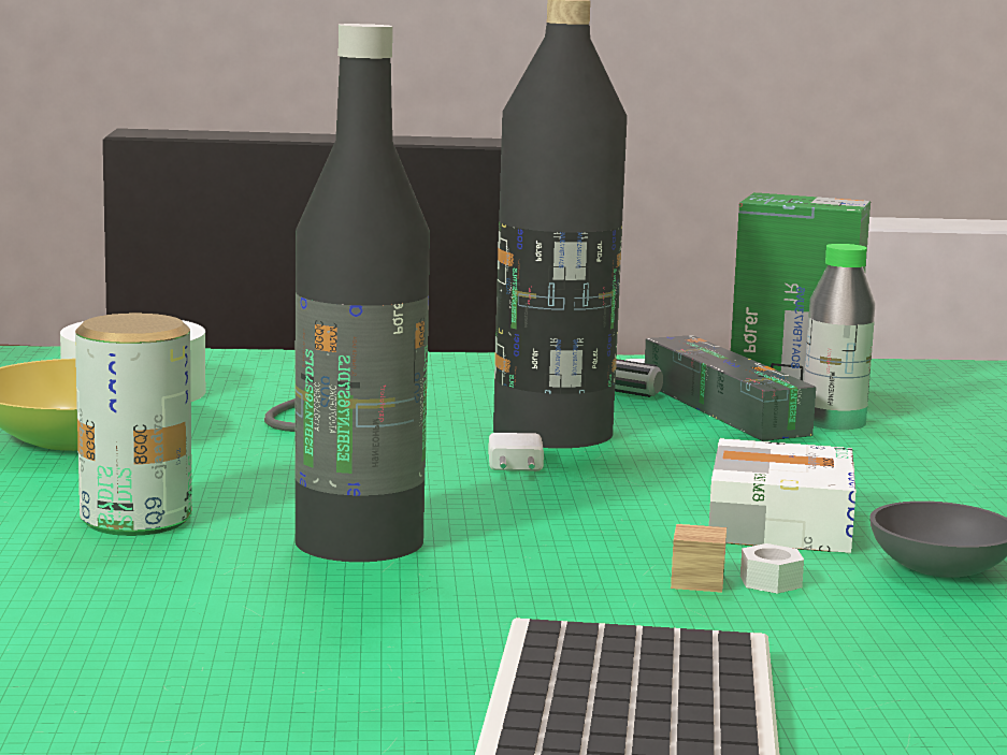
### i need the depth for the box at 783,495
108.4 cm from the camera.

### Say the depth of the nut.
It's about 101.3 cm away.

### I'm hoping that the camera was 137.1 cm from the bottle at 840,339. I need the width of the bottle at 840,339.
Maybe 4.8 cm.

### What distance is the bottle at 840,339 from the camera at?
135.2 cm or so.

